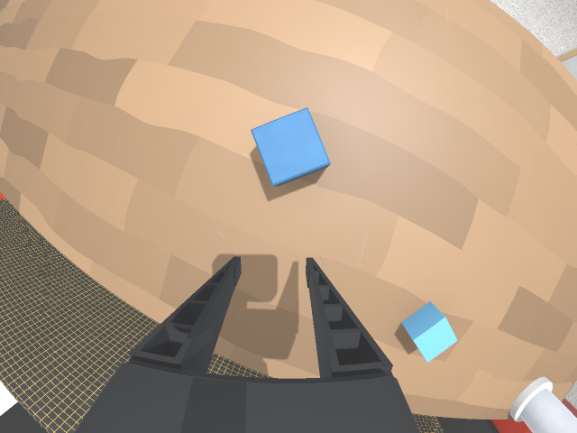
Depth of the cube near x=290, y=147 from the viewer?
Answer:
around 18 centimeters
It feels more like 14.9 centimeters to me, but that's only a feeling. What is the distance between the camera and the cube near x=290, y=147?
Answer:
around 18 centimeters
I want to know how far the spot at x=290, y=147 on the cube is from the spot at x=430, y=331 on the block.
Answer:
around 19.7 centimeters
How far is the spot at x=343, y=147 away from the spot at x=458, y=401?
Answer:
around 36.3 centimeters
